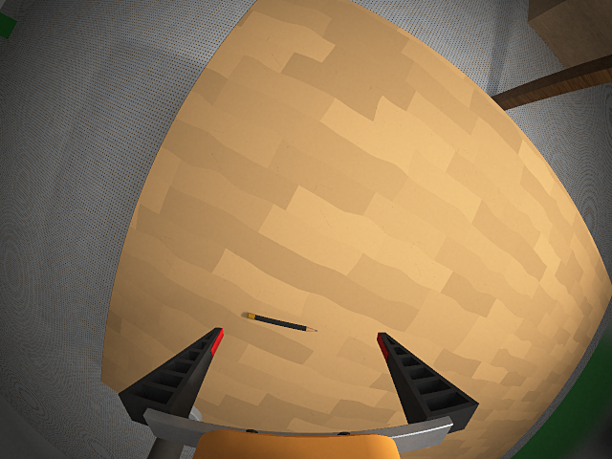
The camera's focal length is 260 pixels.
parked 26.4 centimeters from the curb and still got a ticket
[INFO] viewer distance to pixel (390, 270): 37.6 centimeters.
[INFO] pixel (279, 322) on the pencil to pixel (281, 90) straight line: 34.1 centimeters.
